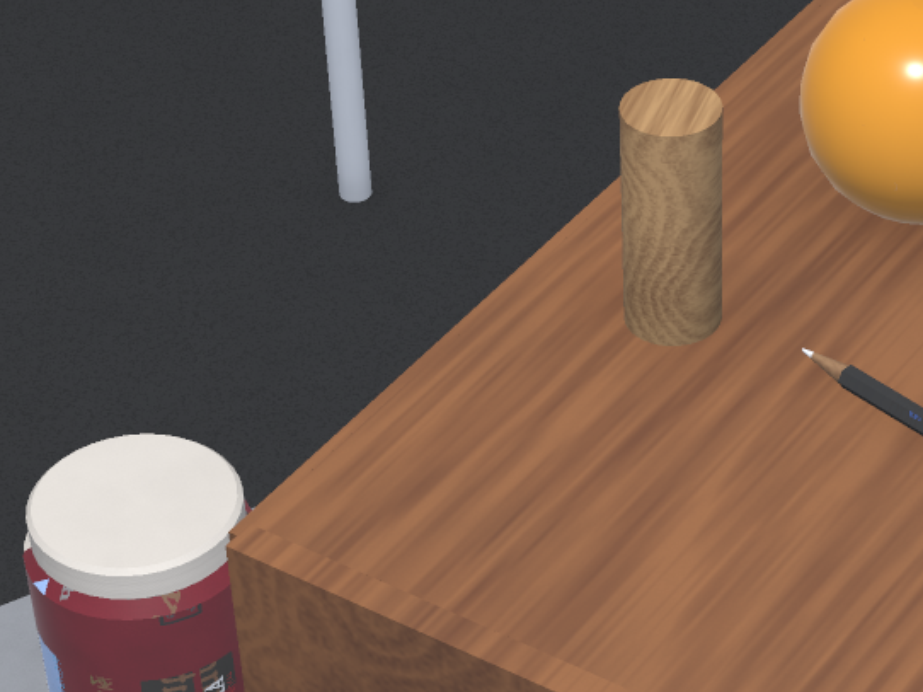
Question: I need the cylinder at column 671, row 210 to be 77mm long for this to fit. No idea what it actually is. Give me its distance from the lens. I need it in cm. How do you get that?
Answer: True span ≈ 8.6 cm
Endpoints: (670, 79), (670, 345)
Apparent span = 345 - 79 = 266 px
Focal length ≈ 3290 px
Depth = focal length * true span / apparent span = 3290 * 8.6 / 266 = 106.4 cm
